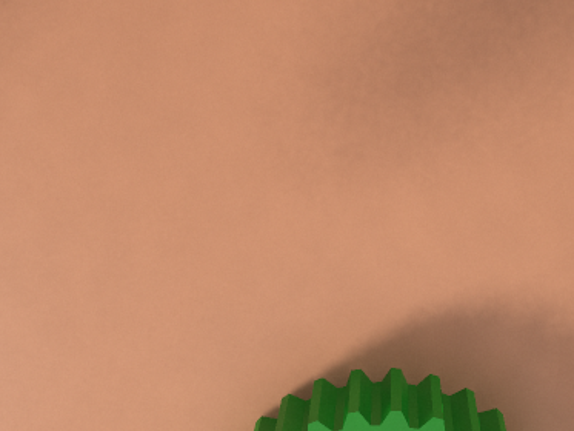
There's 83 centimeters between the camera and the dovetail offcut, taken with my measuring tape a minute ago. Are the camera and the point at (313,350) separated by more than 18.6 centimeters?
no
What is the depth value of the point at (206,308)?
about 12.2 centimeters
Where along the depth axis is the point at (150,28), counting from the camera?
about 10.9 centimeters
